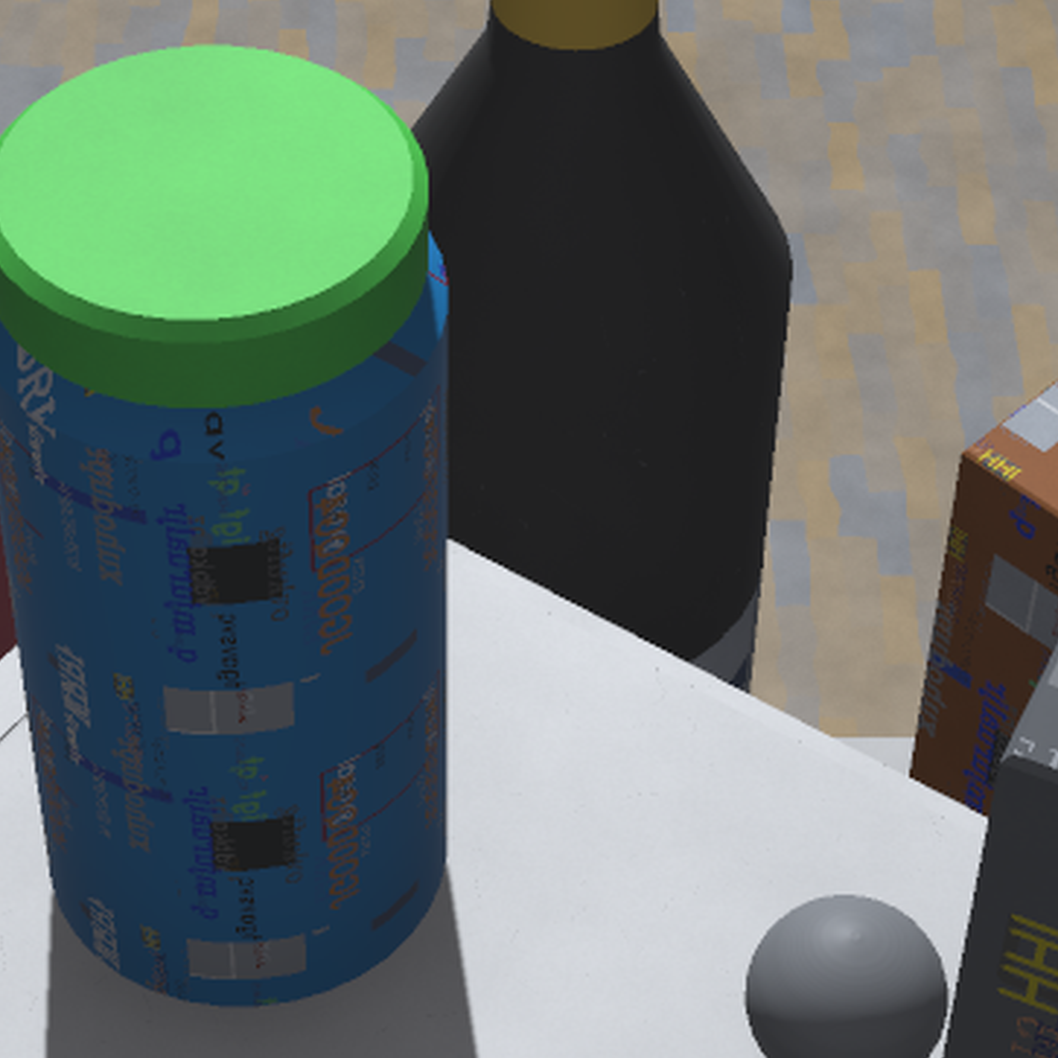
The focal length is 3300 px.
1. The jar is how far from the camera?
41.5 centimeters
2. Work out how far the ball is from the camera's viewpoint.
46.9 centimeters
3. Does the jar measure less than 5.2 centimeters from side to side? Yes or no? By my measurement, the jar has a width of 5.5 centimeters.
No
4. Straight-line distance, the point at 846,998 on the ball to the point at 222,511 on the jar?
11.2 centimeters
